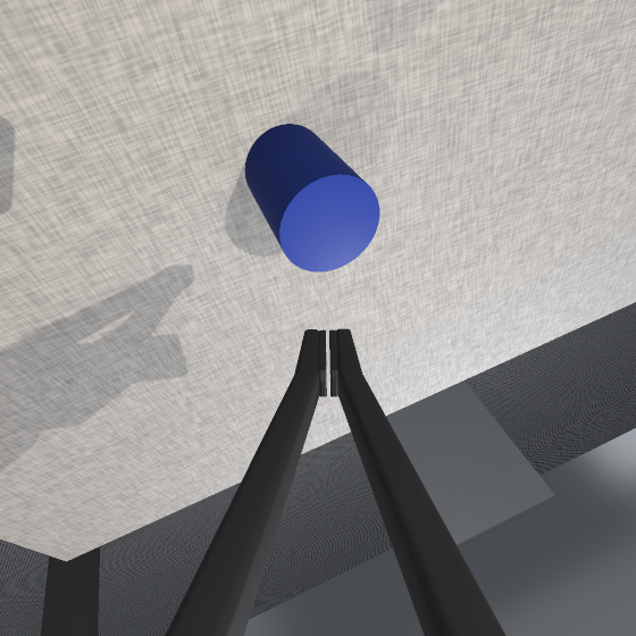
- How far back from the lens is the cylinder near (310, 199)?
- 0.163 meters
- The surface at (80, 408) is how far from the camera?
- 0.281 meters
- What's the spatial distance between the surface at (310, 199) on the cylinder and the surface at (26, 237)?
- 0.145 meters
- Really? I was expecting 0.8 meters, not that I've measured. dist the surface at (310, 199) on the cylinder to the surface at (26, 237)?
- 0.145 meters
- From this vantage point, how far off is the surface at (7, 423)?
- 0.267 meters
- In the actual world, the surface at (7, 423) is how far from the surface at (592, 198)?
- 0.469 meters
